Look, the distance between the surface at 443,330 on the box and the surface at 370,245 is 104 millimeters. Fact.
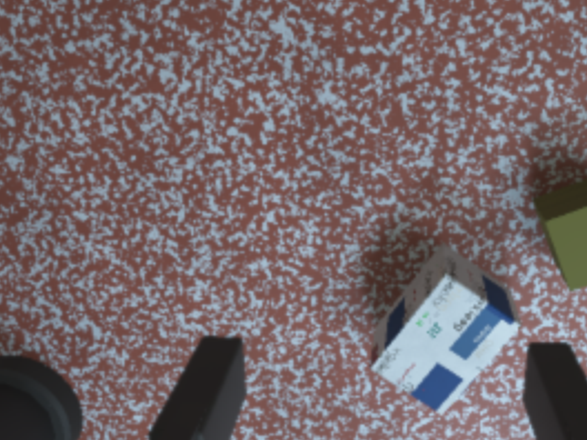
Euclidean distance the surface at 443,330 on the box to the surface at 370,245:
104 millimeters
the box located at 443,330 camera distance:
485 millimeters
